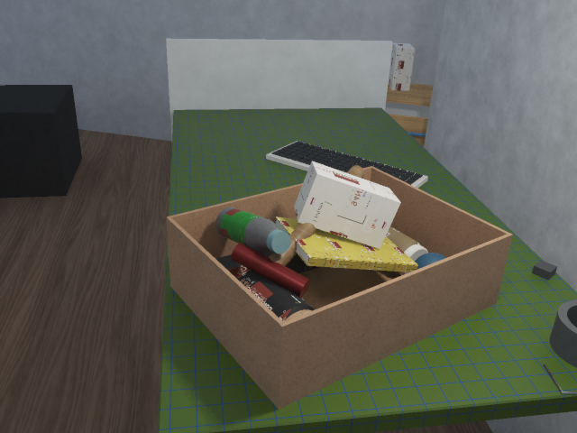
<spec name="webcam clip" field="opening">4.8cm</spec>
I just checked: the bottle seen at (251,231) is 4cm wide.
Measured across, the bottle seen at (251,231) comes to 4cm.
